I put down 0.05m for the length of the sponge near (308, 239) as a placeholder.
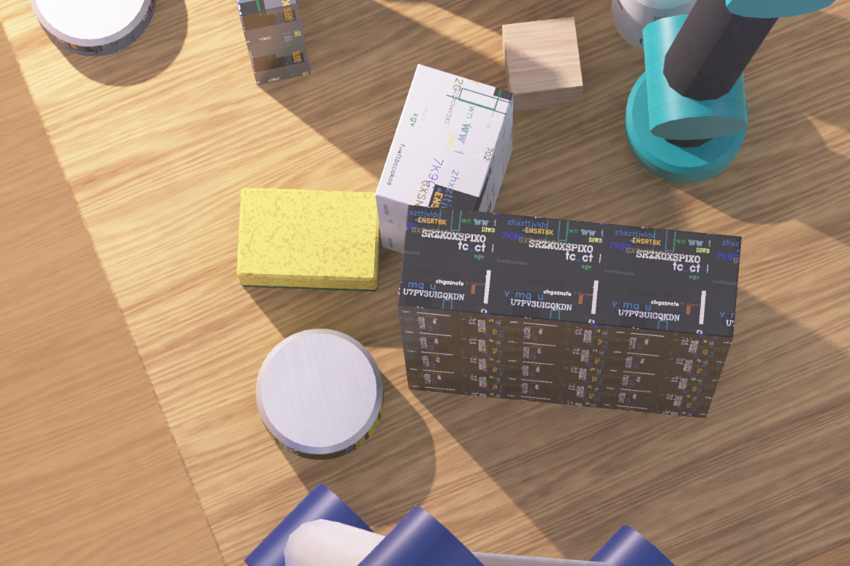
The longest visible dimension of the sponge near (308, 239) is 0.09m.
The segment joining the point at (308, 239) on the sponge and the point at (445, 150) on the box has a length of 0.16m.
